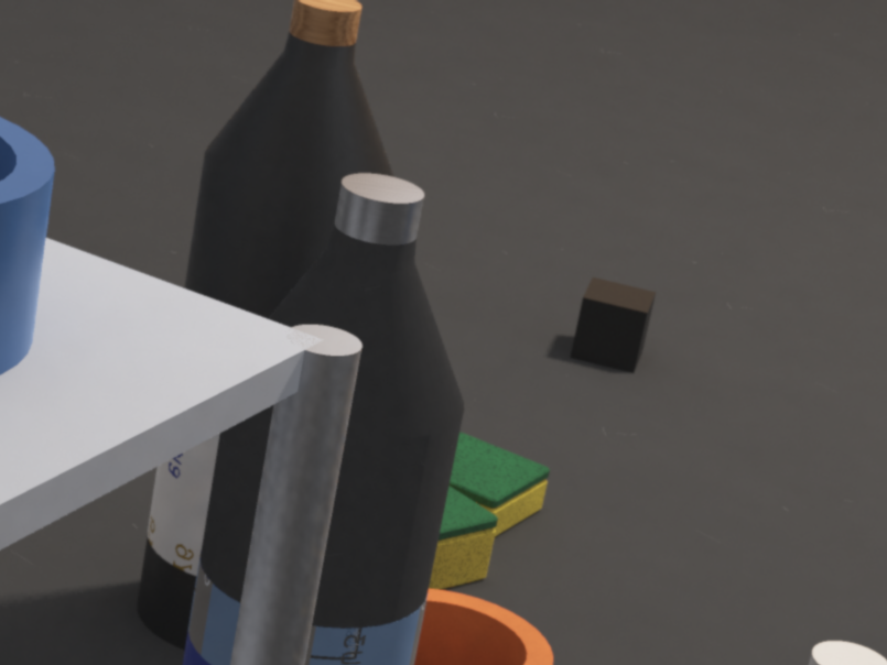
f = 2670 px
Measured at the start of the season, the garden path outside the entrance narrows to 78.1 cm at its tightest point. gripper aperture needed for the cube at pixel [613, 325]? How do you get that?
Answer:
Depth ≈ 168.8 cm
Opposite edges: (579, 317), (645, 332)
Apparent span = sqrt((645 - 579)^2 + (332 - 317)^2) = 68 px
Real span = depth * apparent span / focal length = 168.8 * 68 / 2670 = 4.3 cm
